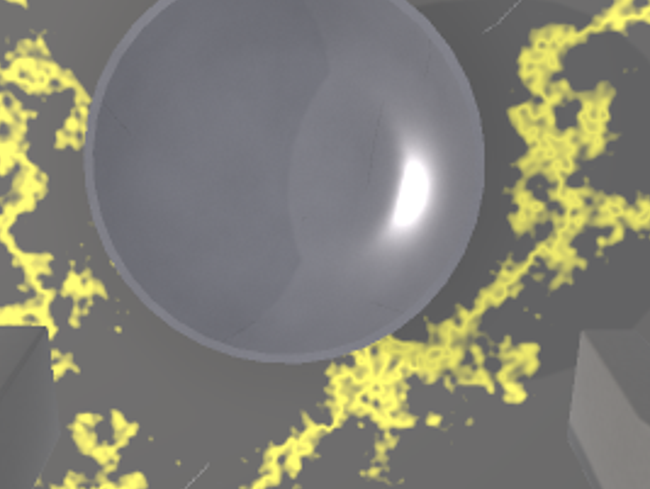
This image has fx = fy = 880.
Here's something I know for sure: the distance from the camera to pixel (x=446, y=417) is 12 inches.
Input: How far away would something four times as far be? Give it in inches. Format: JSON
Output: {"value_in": 48}
